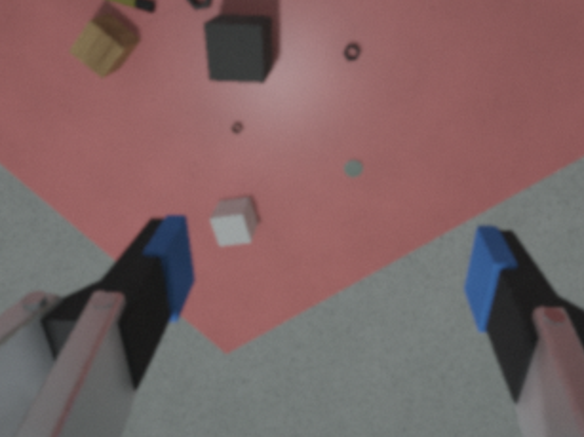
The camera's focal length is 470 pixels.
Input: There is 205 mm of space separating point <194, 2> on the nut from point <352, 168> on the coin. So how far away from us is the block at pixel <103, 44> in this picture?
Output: 389 mm.
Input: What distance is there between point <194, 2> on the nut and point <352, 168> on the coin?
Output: 205 mm.
